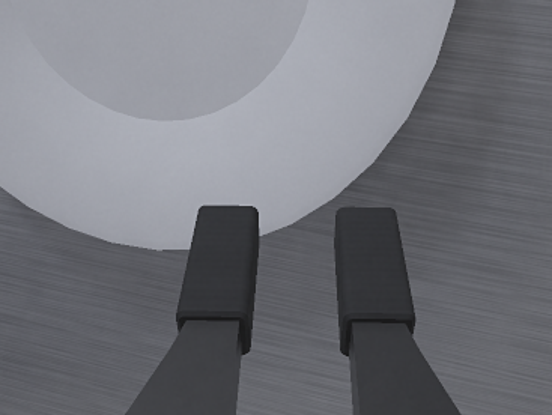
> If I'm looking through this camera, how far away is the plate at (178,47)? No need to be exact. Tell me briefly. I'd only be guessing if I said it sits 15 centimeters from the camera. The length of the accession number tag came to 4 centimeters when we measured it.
That's 17 centimeters.
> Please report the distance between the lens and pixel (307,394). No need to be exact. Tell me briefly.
Approximately 20 centimeters.
